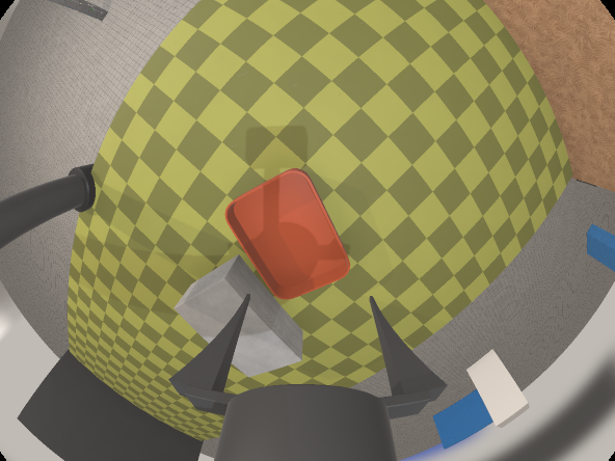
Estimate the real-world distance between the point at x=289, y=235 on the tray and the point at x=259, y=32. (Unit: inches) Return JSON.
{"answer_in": 11.8}

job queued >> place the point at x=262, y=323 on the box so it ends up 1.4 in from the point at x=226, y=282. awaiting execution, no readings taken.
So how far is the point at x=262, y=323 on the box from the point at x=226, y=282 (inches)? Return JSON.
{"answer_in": 3.1}

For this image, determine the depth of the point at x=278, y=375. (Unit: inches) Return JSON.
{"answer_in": 18}

